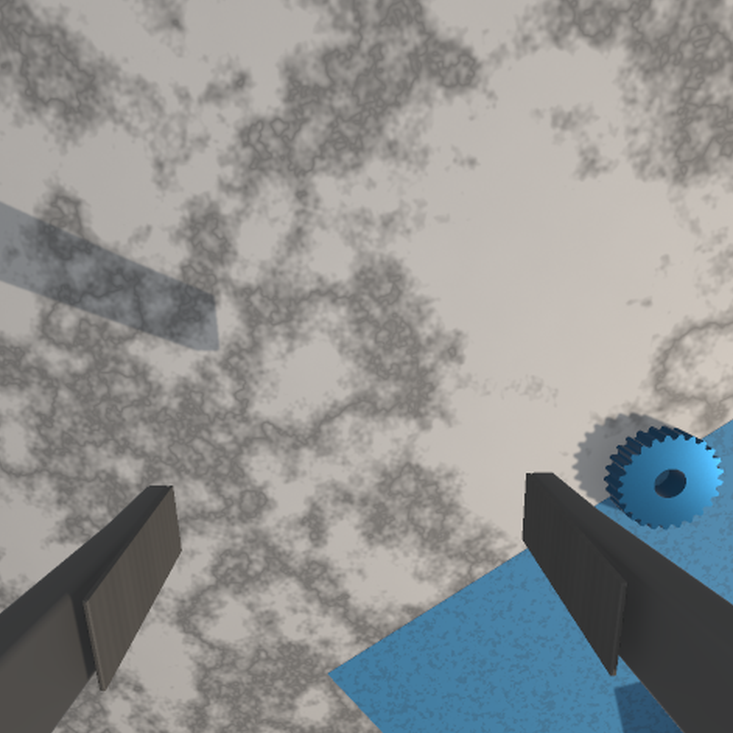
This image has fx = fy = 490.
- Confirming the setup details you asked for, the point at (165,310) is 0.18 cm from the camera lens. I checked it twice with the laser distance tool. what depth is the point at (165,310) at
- 0.18 cm can't be right. It looks like about 0.178 m.
